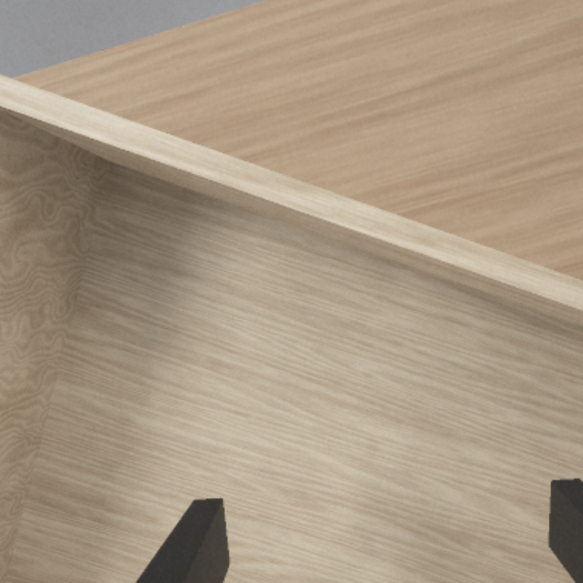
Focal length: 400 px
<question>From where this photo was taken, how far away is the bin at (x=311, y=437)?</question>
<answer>16.7 centimeters.</answer>
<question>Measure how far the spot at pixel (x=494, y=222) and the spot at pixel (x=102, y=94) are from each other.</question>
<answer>About 16.4 centimeters apart.</answer>
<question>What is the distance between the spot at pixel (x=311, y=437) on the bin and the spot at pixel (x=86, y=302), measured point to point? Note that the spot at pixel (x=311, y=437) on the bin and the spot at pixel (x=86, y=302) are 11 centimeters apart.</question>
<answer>11 centimeters</answer>
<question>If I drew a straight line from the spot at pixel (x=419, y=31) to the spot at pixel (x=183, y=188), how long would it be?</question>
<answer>I get 11 centimeters.</answer>
